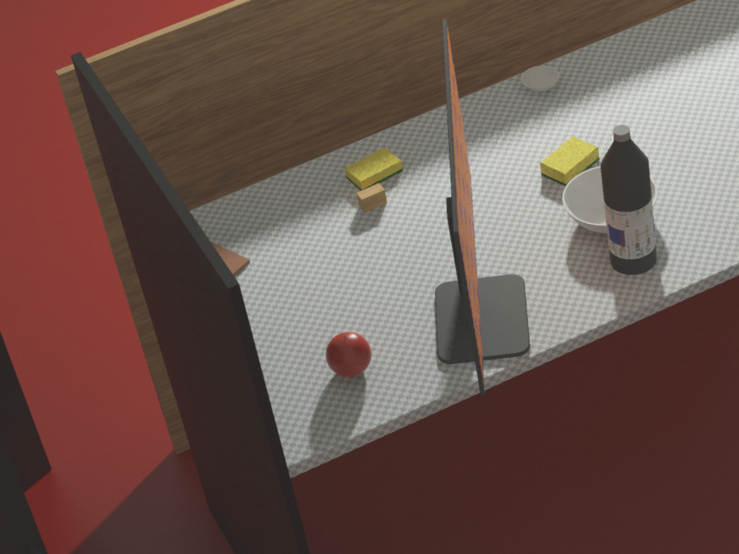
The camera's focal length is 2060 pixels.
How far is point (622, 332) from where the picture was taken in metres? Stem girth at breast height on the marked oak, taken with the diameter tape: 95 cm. 4.97 metres
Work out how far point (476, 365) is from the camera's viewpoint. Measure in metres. 3.5 metres
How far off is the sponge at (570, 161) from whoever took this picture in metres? 4.09 metres
